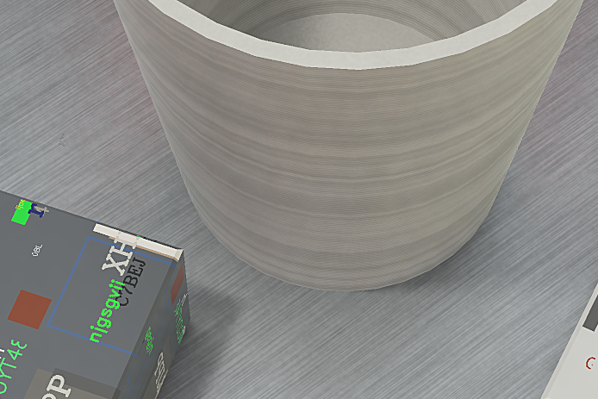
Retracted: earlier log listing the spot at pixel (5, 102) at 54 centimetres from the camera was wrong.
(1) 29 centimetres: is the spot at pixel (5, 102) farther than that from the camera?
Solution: yes
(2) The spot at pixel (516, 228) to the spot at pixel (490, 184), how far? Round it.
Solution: 3 centimetres
